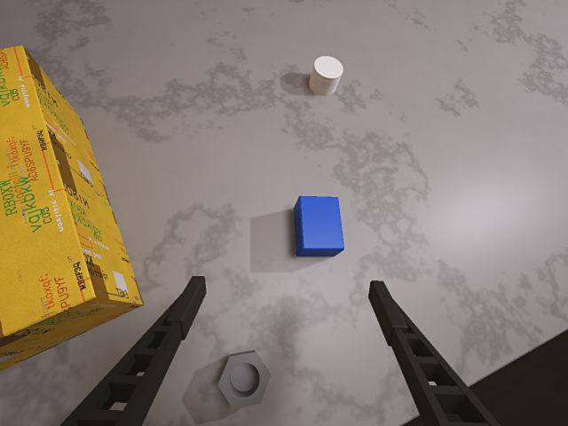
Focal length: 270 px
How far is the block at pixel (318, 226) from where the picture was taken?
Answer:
around 227 mm
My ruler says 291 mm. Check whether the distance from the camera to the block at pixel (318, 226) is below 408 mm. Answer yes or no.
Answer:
yes
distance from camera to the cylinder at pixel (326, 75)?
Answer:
around 381 mm
